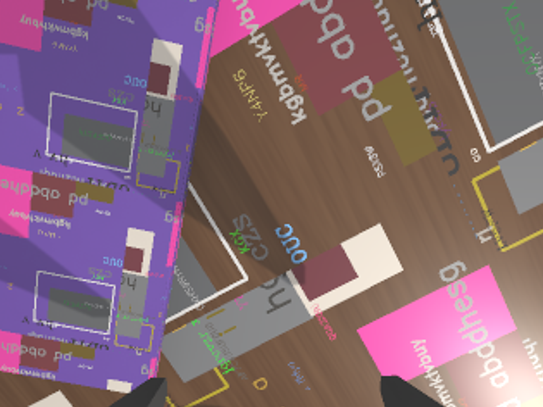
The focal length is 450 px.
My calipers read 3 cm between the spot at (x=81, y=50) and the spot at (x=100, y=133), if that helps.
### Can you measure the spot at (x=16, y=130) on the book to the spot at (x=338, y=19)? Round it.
13 cm

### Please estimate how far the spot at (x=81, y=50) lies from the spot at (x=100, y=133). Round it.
3 cm

